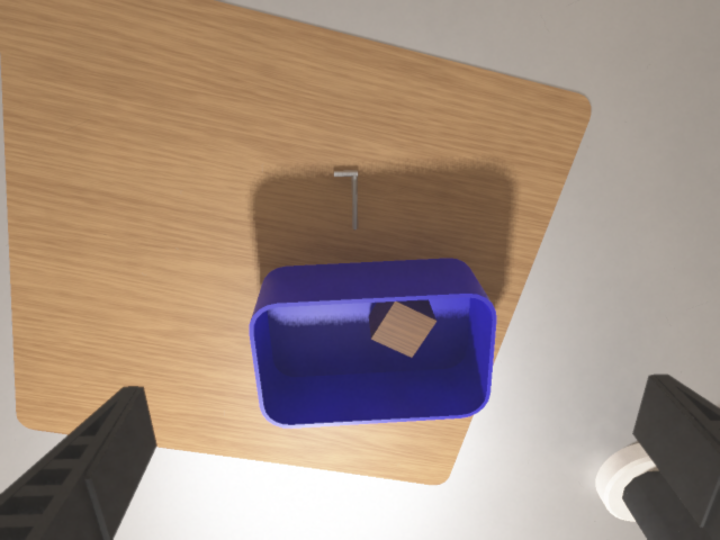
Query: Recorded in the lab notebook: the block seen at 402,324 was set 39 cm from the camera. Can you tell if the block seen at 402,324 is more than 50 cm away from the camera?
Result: No
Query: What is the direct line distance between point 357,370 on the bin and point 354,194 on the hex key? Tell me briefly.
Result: Straight line: 16 cm.
